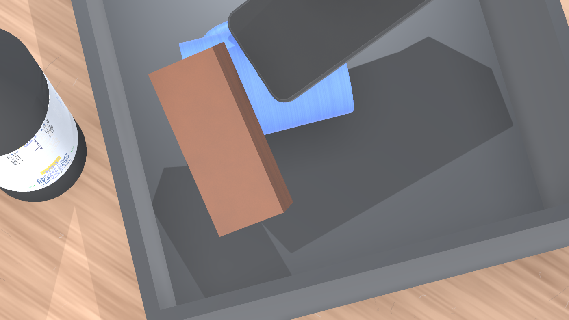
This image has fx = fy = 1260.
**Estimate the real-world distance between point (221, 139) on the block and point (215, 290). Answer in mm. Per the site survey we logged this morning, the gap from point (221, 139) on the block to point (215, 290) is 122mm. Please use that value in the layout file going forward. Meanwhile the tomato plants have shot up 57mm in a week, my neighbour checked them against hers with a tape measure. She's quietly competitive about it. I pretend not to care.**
122 mm

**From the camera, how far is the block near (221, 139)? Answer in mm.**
752 mm

